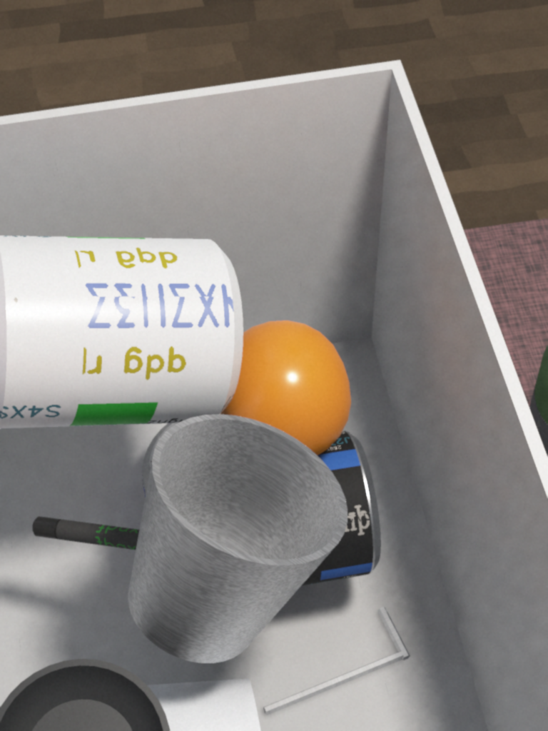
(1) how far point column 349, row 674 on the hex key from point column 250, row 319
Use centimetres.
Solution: approximately 22 cm
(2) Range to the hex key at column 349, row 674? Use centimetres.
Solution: approximately 68 cm
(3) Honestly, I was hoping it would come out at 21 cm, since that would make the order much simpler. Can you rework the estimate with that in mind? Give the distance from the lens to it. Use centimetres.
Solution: approximately 68 cm
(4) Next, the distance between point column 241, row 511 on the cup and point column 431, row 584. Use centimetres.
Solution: approximately 17 cm
